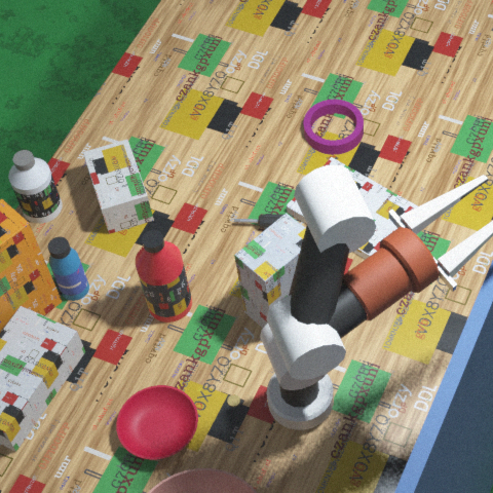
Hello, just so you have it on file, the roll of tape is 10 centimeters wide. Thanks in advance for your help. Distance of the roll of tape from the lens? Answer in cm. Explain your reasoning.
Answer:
Actual span = 10.0 cm (your figure)
Opposite edges: (304, 127), (363, 127)
Apparent span = 363 - 304 = 59 px
Focal length ≈ 1230 px
Depth = focal length * actual span / apparent span = 1230 * 10.0 / 59 = 208.5 cm
